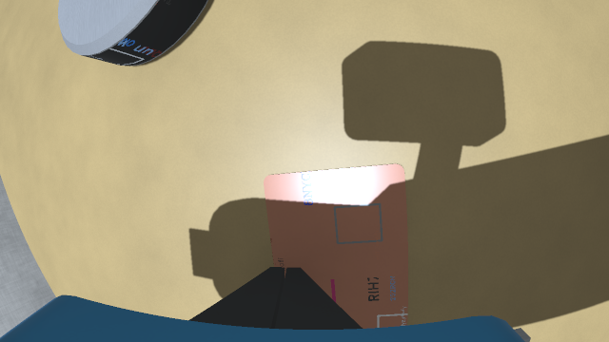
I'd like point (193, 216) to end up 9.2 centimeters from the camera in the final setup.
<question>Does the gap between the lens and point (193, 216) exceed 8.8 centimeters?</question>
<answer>yes</answer>
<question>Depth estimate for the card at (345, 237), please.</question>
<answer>11.3 centimeters</answer>
